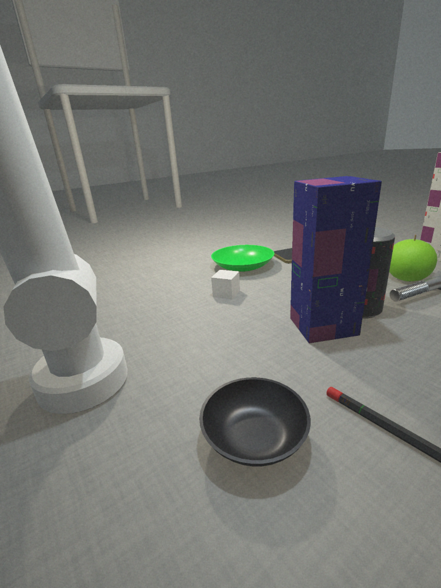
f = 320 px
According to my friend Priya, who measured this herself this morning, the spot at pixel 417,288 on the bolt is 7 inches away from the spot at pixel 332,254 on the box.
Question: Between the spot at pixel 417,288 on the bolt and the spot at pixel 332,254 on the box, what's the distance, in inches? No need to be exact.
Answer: 7 inches

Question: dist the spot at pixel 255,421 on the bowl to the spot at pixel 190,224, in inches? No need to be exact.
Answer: about 28 inches

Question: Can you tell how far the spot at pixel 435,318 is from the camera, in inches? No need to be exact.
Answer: about 14 inches

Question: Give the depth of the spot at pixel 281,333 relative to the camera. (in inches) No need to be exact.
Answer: about 14 inches

